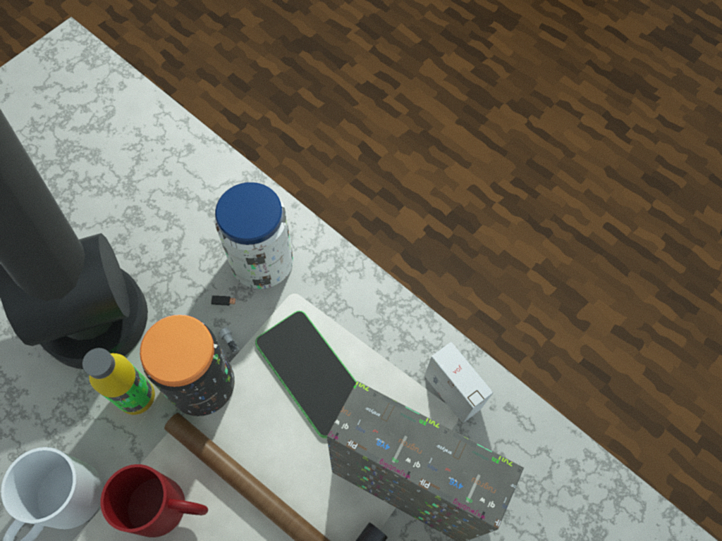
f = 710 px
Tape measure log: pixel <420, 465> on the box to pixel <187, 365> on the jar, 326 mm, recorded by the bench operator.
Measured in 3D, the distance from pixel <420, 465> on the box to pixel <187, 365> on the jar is 326 mm.
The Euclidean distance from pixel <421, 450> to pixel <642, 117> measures 2064 mm.
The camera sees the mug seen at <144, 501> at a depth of 989 mm.
